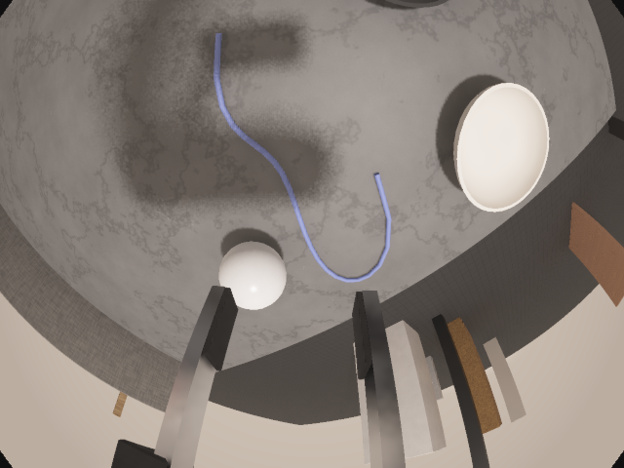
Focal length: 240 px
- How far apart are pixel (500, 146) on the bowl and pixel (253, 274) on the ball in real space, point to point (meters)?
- 0.225 m
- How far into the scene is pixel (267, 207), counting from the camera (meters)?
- 0.186 m
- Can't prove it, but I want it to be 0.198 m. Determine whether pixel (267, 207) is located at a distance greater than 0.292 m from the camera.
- No
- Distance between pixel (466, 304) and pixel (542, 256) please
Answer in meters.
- 0.821 m
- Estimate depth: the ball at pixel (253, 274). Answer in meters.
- 0.164 m
